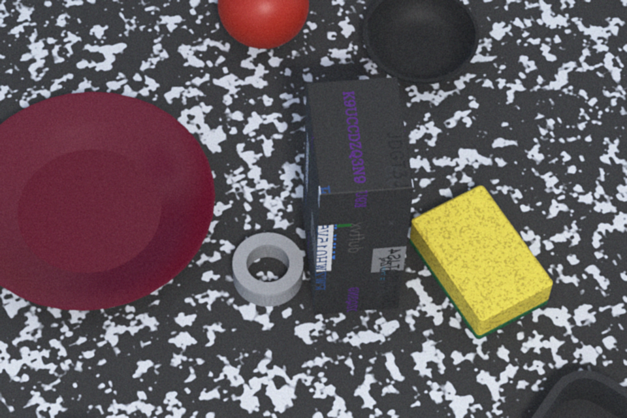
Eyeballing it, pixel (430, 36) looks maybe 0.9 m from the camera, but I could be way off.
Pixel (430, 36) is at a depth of 1.5 m.
